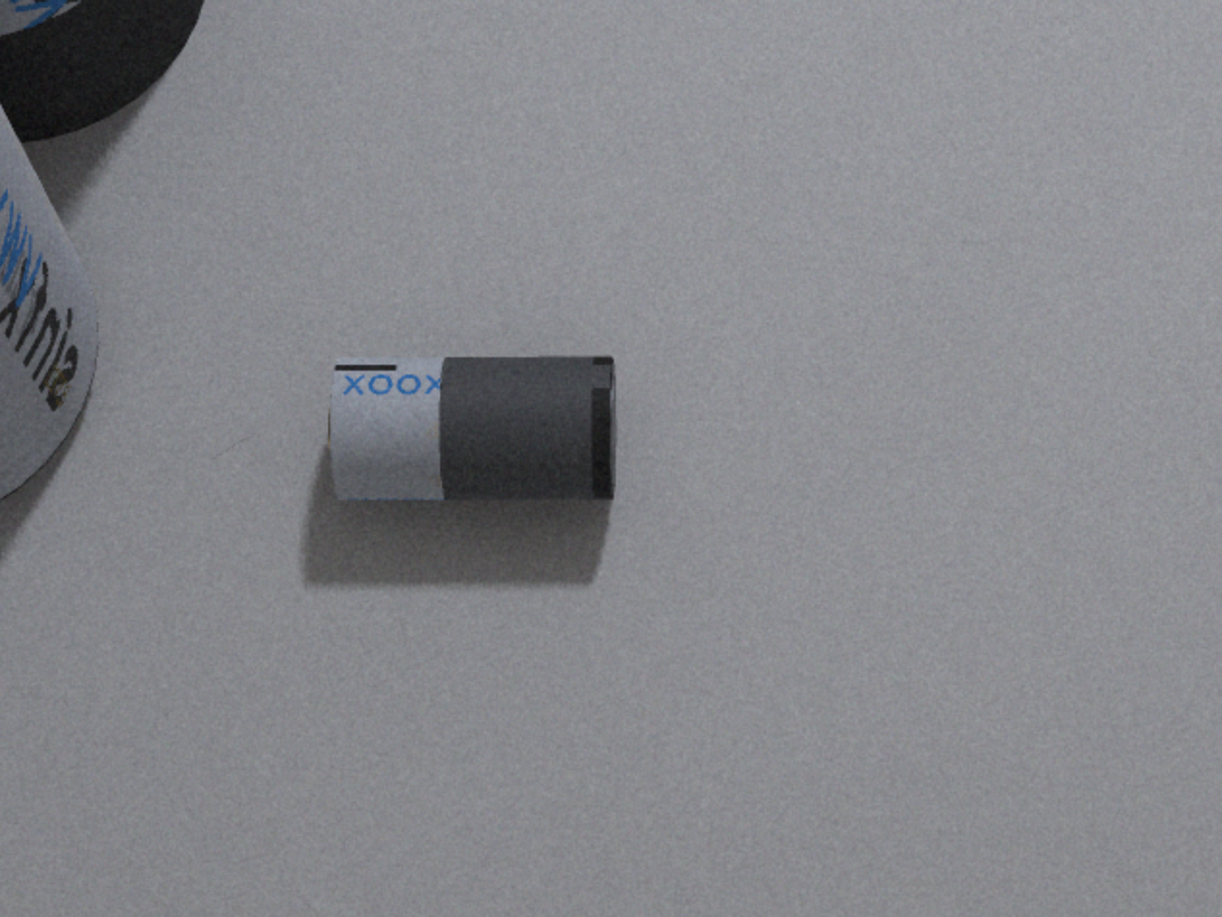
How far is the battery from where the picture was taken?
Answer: It's roughly 47.3 centimetres from the lens.
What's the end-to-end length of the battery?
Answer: My estimate is 5 centimetres.
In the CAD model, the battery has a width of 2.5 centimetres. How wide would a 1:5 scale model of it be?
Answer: That would be 0.5 centimetres.
